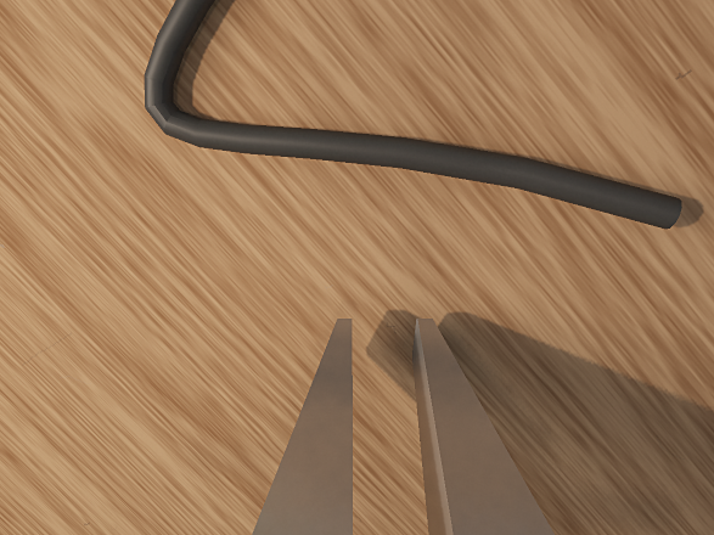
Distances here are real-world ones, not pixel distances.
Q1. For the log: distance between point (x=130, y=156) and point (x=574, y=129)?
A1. Roughly 10.4 centimeters.

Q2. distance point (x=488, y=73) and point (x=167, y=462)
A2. My estimate is 14.3 centimeters.

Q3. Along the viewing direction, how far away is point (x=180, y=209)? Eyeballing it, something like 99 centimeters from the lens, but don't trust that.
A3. It's roughly 12.9 centimeters from the lens.

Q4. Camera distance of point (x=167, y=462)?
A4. The camera is 15.9 centimeters from point (x=167, y=462).

